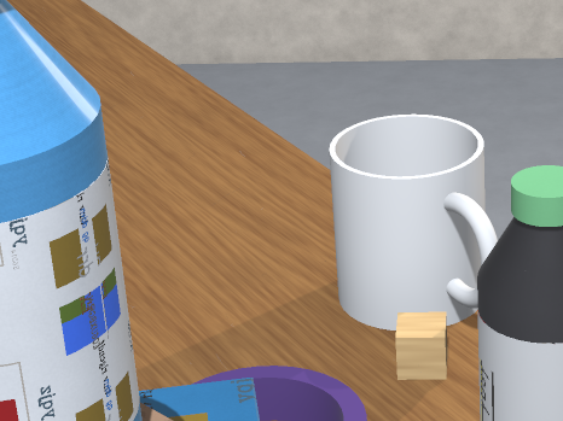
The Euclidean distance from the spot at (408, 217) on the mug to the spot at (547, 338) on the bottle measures 16.7 centimetres.
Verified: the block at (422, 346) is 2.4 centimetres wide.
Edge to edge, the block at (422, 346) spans 2.4 centimetres.
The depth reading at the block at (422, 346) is 79.3 centimetres.
